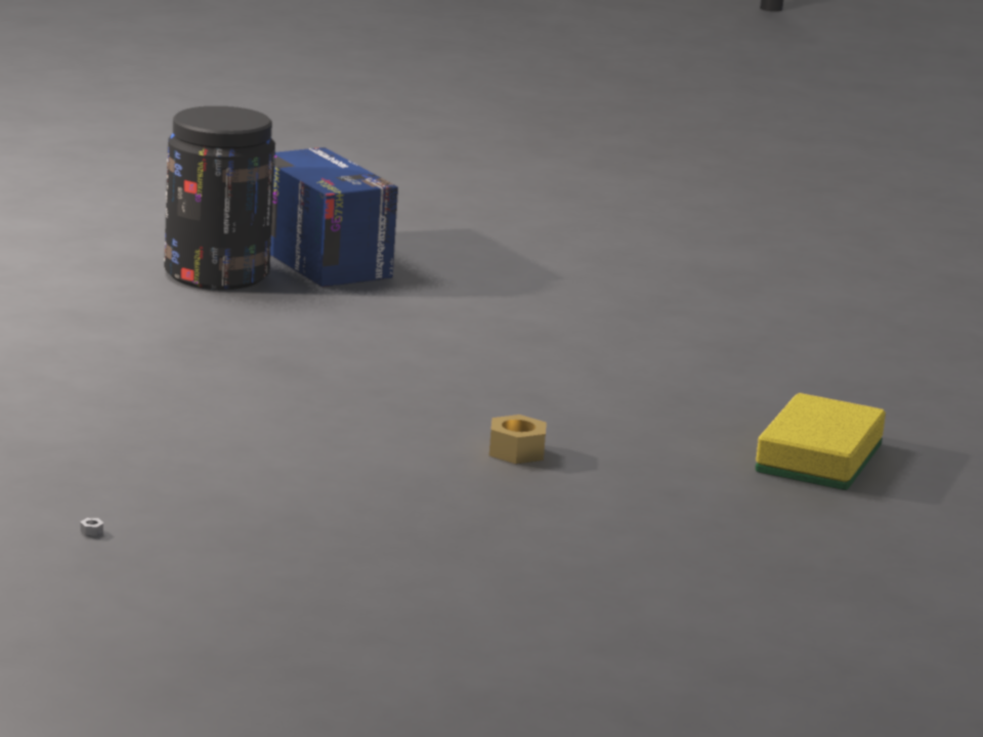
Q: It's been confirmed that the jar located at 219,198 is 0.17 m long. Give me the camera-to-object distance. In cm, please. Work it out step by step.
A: Actual size ~ 17.0 cm (from the question)
Edges: (217, 289), (222, 106)
Apparent size = sqrt((222 - 217)**2 + (289 - 106)**2) = 183 px
Focal length ~ 2690 px
Depth = focal length * actual size / apparent size = 2690 * 17.0 / 183 = 249.9 cm
